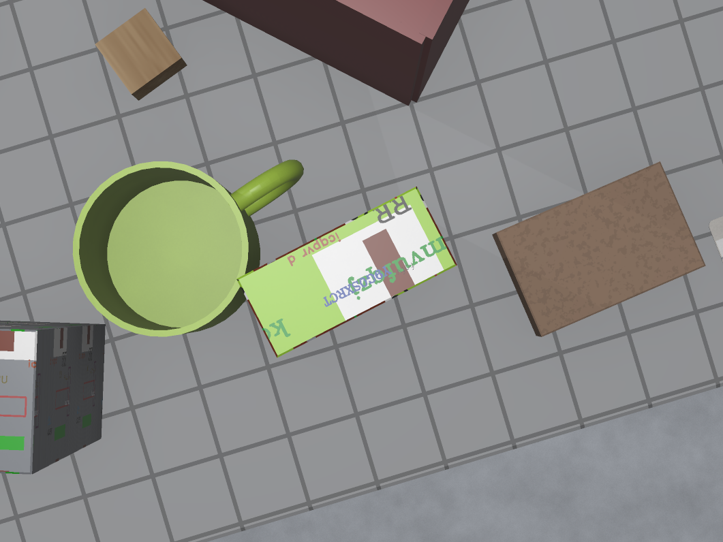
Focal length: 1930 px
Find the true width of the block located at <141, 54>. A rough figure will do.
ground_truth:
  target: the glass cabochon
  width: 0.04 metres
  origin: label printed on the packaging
Roughly 0.03 metres.
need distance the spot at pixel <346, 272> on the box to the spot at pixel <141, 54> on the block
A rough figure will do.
Somewhere around 0.22 metres.
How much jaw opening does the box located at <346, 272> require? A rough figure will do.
Roughly 0.04 metres.
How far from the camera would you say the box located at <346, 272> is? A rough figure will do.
Estimated at 0.82 metres.
